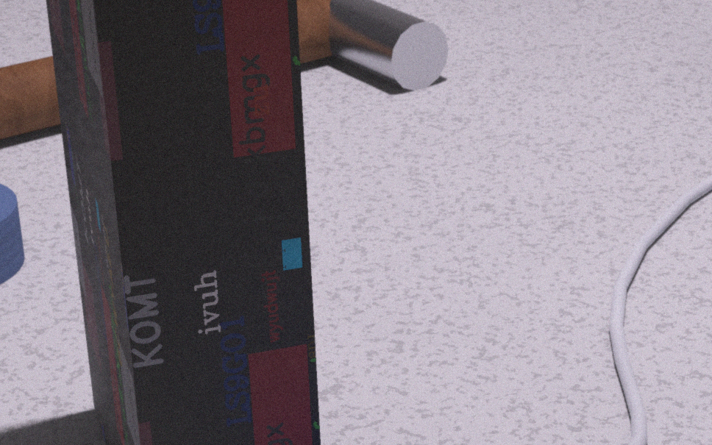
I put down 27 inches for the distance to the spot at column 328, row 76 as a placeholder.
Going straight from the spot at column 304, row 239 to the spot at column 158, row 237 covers 1 inch.
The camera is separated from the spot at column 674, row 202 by 21 inches.
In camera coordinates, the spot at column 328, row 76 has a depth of 26 inches.
